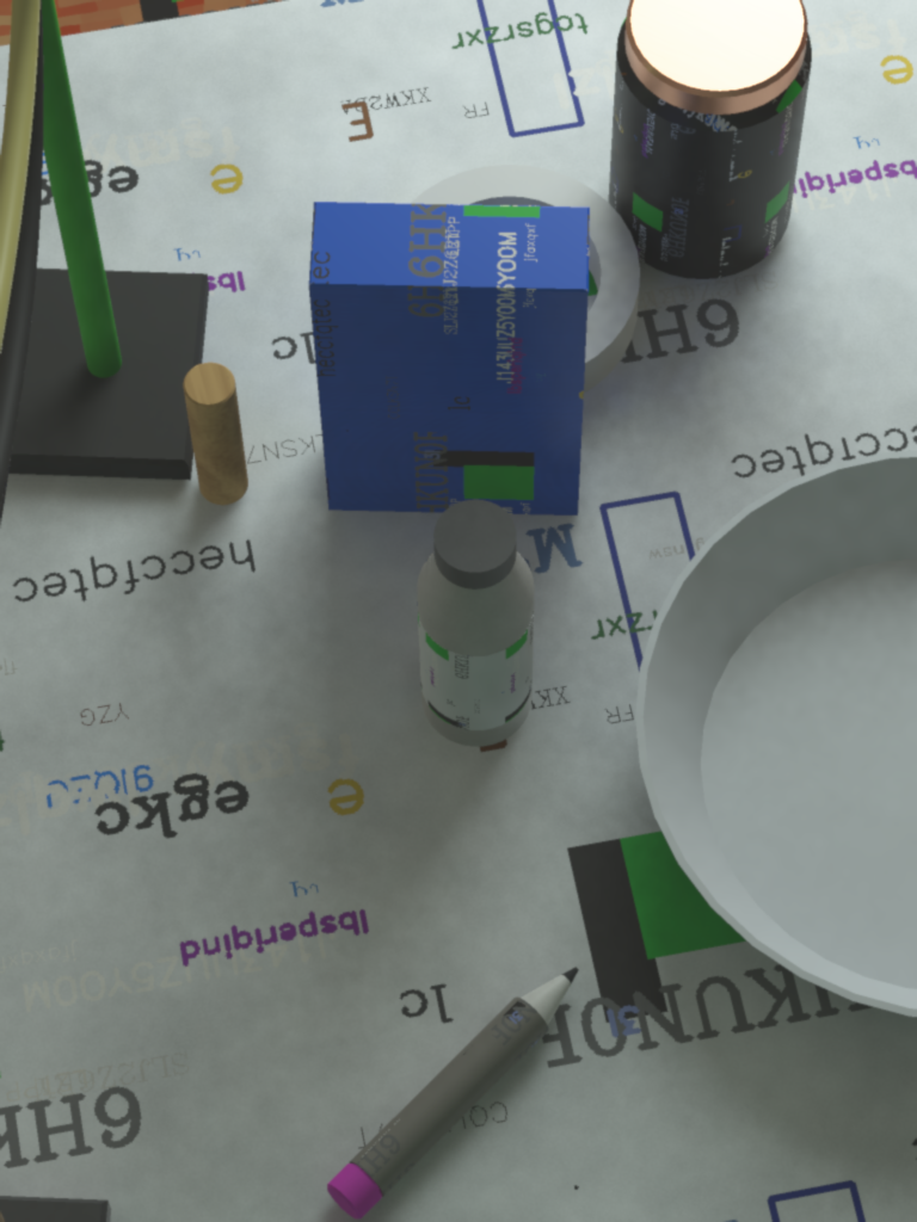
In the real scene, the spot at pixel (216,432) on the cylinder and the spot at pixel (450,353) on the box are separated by 0.11 m, point to point.
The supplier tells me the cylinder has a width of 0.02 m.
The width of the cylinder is 0.02 m.
